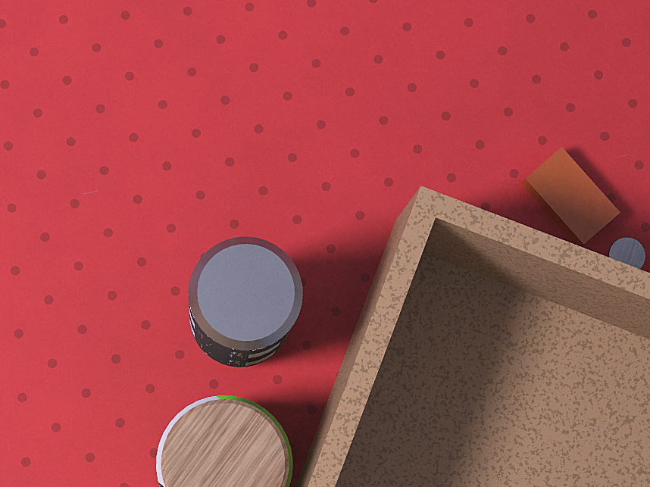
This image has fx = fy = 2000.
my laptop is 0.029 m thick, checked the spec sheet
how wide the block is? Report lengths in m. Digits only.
0.03
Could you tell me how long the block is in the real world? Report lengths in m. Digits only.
0.05
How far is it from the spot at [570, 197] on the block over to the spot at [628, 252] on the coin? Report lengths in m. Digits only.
0.04
